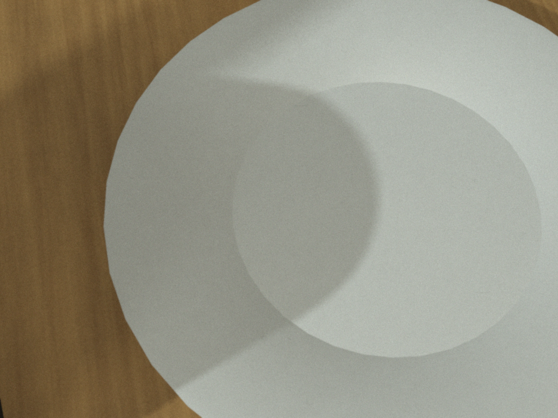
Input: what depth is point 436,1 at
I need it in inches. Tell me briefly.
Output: Looks like 10 in.
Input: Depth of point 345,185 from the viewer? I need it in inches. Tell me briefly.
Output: 9 in or so.
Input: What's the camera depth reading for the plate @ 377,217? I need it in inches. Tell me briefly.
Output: Approximately 9 in.
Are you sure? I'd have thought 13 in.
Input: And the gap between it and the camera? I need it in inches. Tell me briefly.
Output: Looks like 9 in.
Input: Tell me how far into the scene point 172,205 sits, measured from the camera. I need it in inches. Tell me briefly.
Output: Estimated at 9 in.
